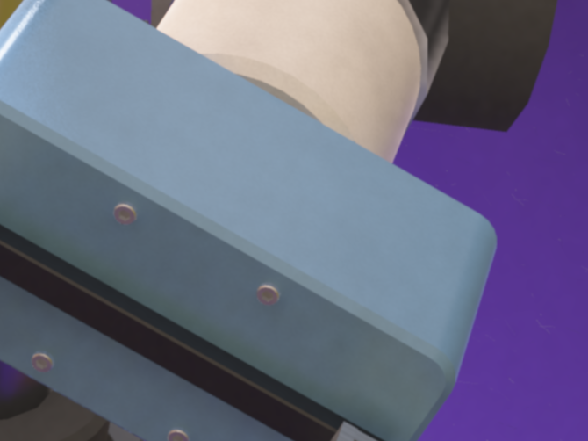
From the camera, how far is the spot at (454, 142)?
116.2 inches.
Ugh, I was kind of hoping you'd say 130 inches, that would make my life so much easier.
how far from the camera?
116.2 inches.
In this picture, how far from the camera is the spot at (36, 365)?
19.7 inches.
